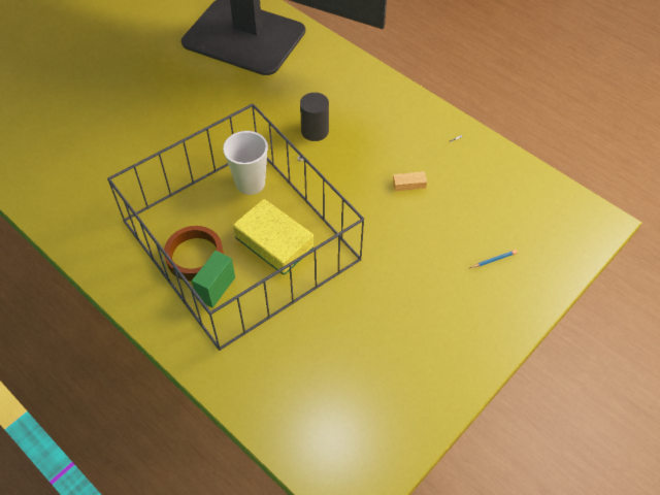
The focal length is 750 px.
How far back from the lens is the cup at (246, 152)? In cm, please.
It's 129.7 cm away.
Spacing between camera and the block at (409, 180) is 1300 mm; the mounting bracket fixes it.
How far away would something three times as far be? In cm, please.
It works out to 390 cm.
